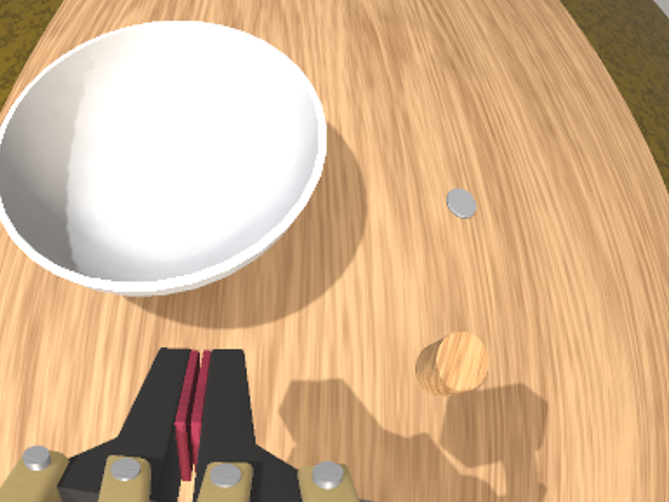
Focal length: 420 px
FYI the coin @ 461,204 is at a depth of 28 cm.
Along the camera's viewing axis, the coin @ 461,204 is 28 cm out.
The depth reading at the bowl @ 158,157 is 24.4 cm.
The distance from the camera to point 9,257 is 20 cm.
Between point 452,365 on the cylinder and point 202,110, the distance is 21.3 cm.
